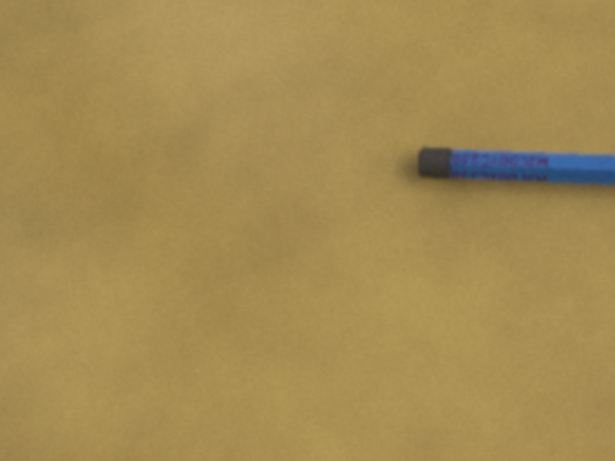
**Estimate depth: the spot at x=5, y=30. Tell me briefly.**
35.9 centimeters, roughly.

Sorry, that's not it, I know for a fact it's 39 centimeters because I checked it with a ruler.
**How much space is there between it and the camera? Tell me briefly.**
39 centimeters.

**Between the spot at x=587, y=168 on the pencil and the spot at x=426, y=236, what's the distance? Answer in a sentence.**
I get 6.2 centimeters.

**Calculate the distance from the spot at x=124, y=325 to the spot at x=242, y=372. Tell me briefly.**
Straight line: 5.4 centimeters.

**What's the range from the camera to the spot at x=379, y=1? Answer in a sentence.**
It's 34.6 centimeters away.

